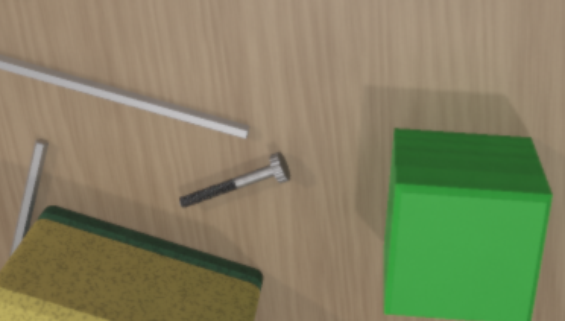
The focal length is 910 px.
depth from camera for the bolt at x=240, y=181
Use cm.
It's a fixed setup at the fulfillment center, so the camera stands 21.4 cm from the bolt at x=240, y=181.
21.4 cm
